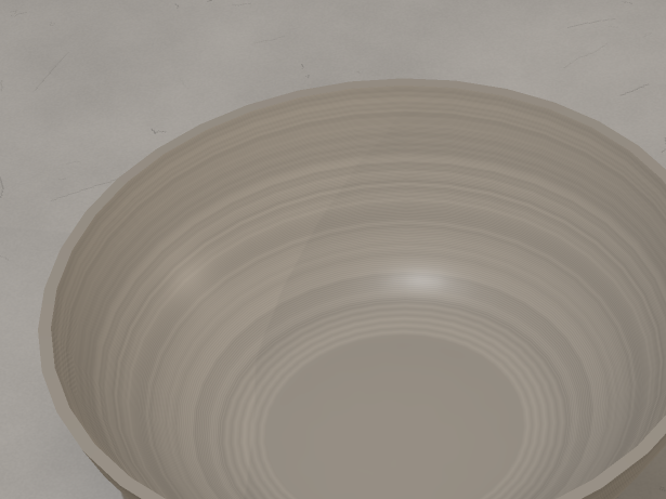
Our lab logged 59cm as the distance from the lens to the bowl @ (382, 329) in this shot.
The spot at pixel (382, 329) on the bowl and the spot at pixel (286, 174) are 5.4cm apart.
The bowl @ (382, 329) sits 59cm from the camera.
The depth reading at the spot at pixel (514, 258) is 58.8cm.
